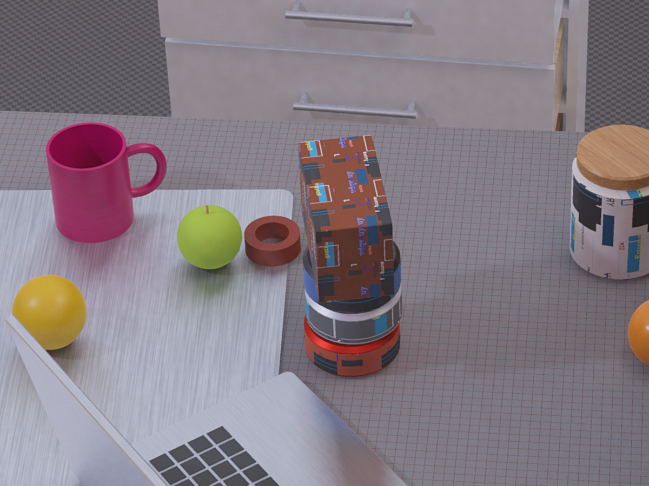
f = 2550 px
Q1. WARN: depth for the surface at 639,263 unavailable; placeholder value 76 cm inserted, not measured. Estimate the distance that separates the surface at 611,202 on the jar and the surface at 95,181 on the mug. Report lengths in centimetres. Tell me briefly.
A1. 47 cm or so.

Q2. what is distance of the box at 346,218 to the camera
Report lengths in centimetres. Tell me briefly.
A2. Roughly 212 cm from the viewpoint.

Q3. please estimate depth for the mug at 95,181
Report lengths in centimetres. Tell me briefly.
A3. Around 236 cm.

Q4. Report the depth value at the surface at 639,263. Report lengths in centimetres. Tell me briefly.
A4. Around 232 cm.

